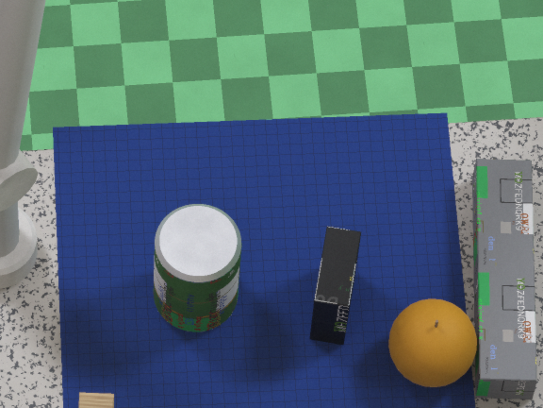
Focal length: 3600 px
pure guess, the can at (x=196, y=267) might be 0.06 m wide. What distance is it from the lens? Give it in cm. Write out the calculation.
Real span: about 7.3 cm
Edges: (154, 268), (239, 268)
Span in the image = 239 - 154 = 85 px
Distance from the camera = focal length * real span / span in the image = 3600 * 7.3 / 85 = 309.2 cm
